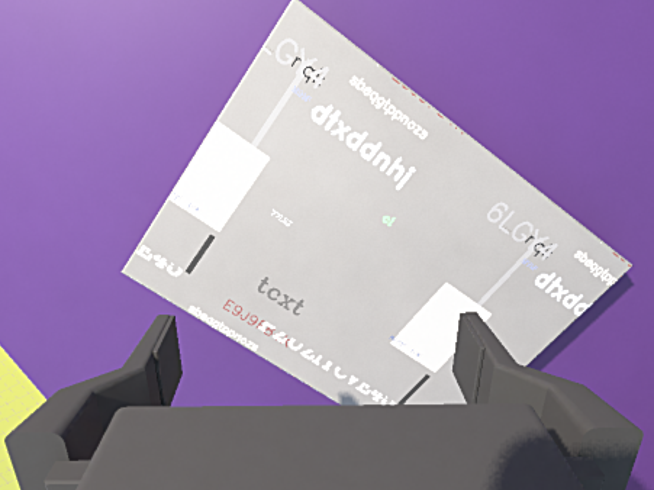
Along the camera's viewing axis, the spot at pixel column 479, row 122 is 23.6 centimeters out.
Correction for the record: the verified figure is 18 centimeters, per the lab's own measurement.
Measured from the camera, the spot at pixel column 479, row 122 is 18 centimeters away.
